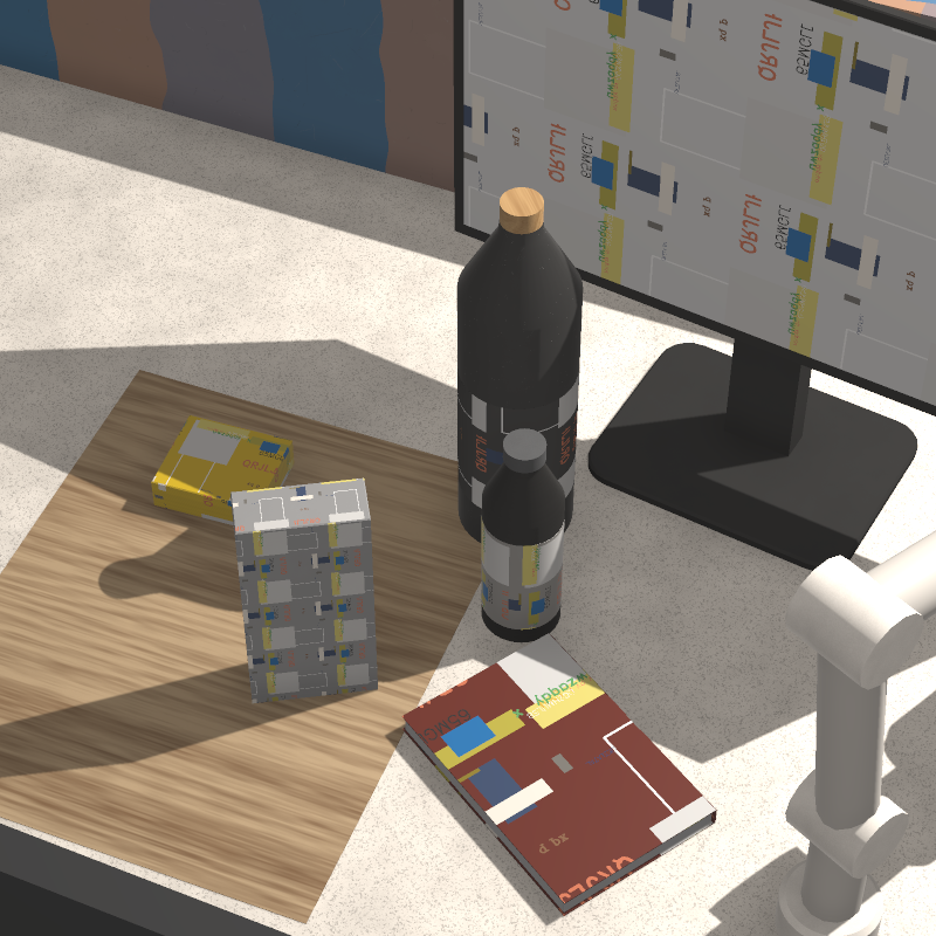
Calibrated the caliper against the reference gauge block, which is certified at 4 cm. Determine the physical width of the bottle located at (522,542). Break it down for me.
Depth ~ 175.6 cm
Edges: (482, 534), (563, 536)
Size in the image = sqrt((563 - 482)**2 + (536 - 534)**2) = 81 px
Focal length ~ 2500 px
Actual size = depth * size in the image / focal length = 175.6 * 81 / 2500 = 5.7 cm
